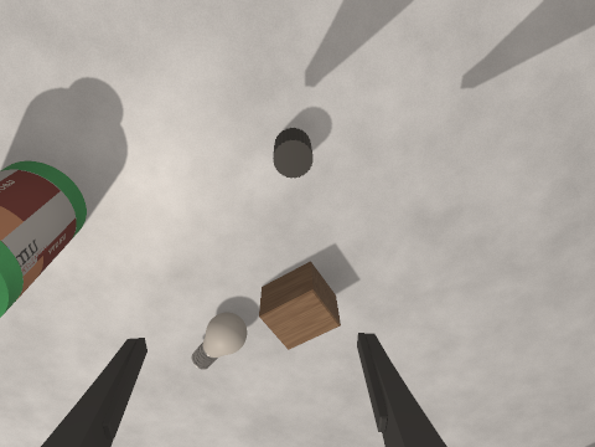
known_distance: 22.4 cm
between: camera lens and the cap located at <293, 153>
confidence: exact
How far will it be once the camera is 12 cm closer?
10.4 cm
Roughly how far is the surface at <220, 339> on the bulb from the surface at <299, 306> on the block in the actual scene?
6.6 cm
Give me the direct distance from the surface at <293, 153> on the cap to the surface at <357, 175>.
5.3 cm
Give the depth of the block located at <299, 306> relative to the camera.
26.4 cm
